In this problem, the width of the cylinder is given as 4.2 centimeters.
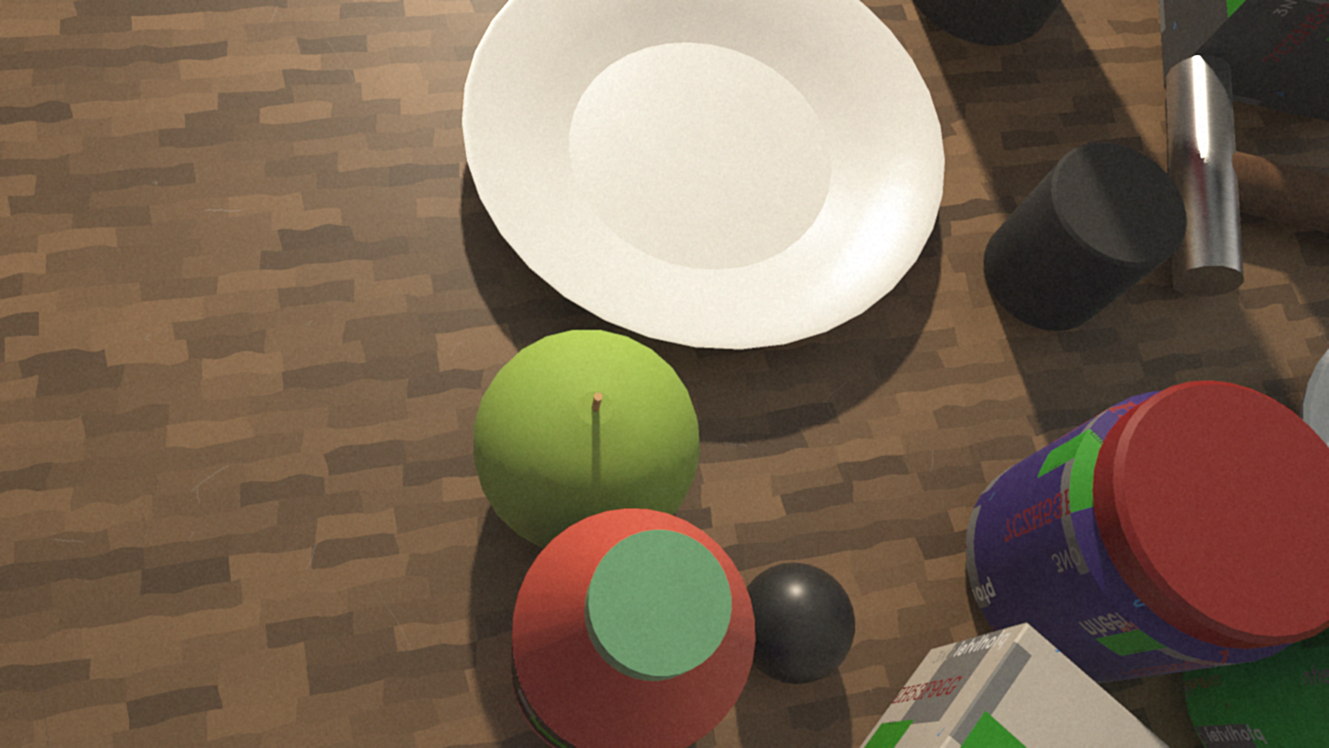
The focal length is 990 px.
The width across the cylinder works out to 4.2 centimeters.
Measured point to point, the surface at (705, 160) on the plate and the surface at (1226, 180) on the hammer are 18.3 centimeters apart.
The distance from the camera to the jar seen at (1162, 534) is 22.9 centimeters.
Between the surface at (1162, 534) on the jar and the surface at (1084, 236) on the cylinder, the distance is 10.4 centimeters.
